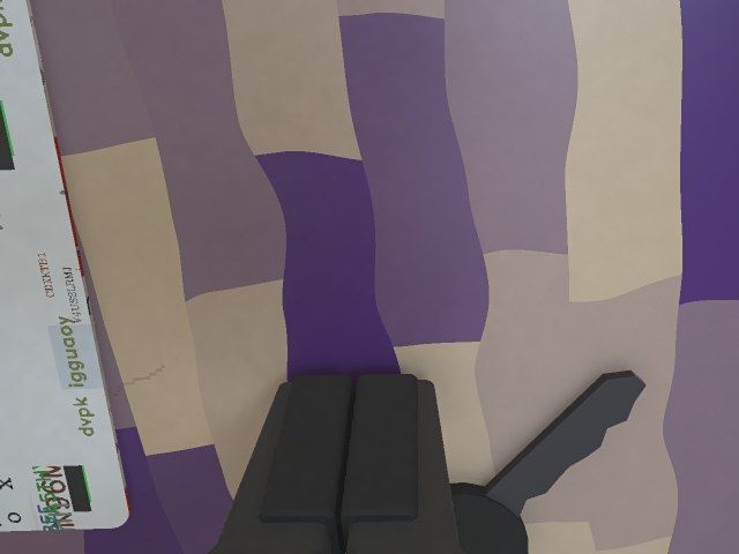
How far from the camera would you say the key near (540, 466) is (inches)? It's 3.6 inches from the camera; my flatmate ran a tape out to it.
3.6 inches
